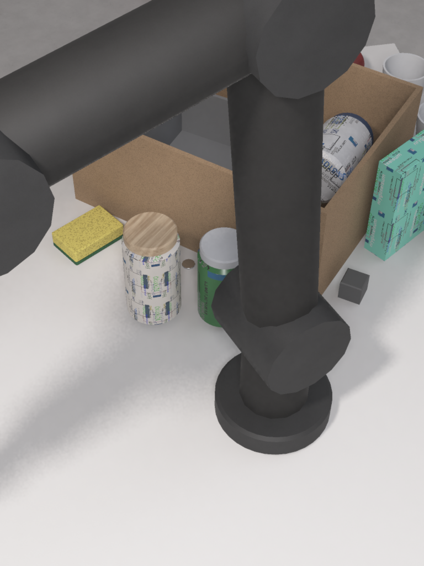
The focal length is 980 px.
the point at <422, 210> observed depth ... 136.9 cm.
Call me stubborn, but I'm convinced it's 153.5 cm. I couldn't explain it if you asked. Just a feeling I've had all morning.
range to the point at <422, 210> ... 136.9 cm.
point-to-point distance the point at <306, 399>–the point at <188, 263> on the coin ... 29.7 cm.
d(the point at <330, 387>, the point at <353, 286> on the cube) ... 17.2 cm.
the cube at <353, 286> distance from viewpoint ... 130 cm.
